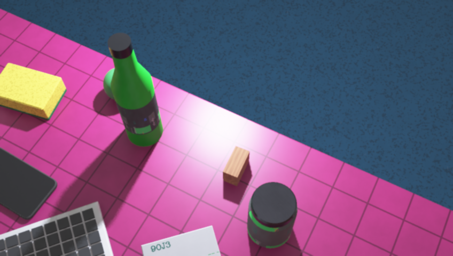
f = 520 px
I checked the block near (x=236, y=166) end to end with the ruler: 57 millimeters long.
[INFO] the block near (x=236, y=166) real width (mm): 28
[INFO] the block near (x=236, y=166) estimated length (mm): 57
